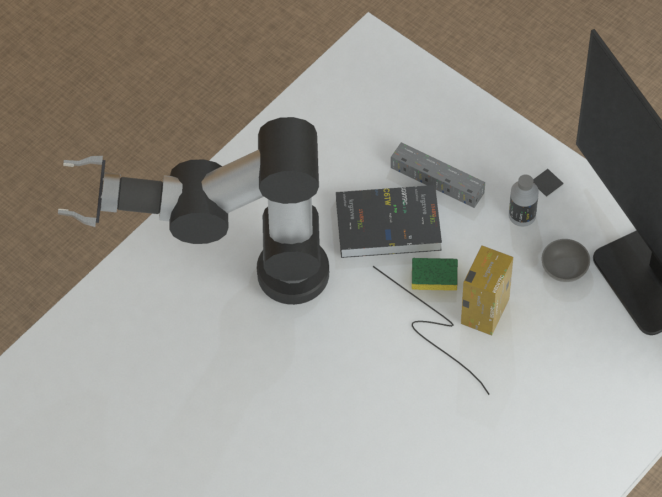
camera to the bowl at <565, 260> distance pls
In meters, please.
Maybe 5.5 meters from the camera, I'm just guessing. About 4.4 meters.
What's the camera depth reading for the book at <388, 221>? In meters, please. 4.5 meters, roughly.
